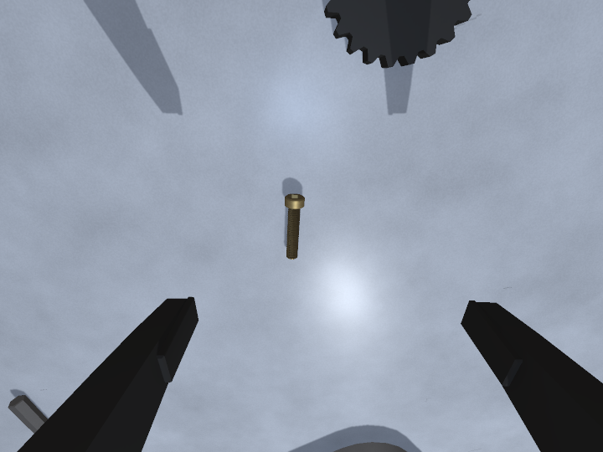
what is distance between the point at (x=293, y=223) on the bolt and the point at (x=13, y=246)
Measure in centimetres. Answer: Roughly 15 centimetres
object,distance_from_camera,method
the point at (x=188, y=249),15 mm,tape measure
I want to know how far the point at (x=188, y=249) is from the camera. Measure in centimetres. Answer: 15 mm can't be right. It looks like about 15 centimetres.
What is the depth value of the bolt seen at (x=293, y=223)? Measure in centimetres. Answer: Roughly 13 centimetres
